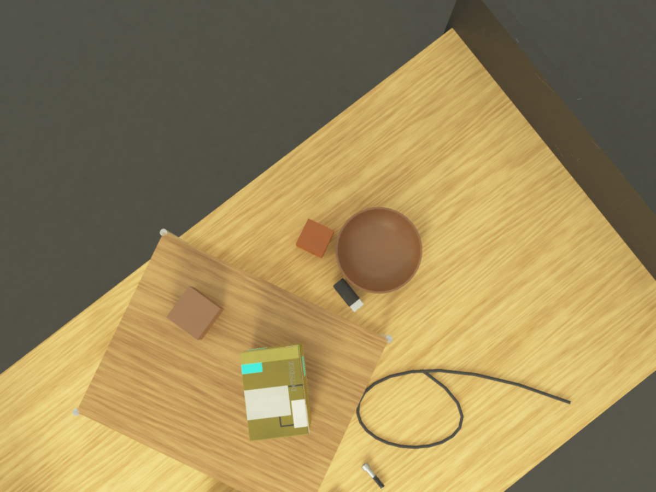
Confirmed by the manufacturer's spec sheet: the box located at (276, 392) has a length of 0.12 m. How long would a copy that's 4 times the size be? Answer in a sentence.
That would be 0.48 m.
